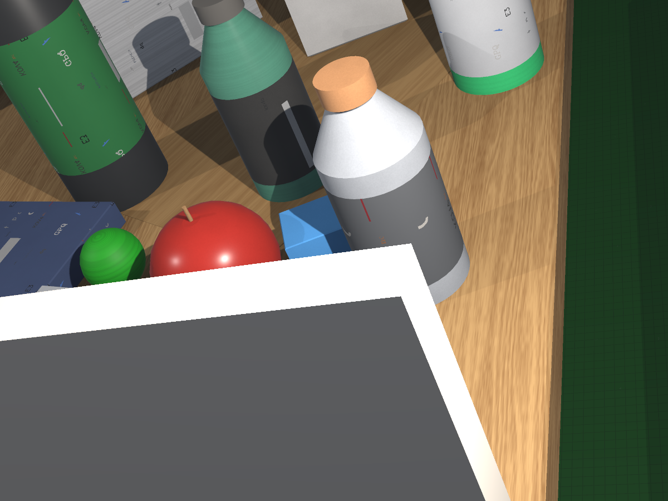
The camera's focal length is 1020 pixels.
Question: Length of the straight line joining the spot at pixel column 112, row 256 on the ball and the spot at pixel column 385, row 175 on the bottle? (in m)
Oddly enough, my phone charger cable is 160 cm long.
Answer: 0.223 meters

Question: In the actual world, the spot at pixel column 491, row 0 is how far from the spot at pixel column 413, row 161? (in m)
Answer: 0.196 meters

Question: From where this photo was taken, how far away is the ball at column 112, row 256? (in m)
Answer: 0.653 meters

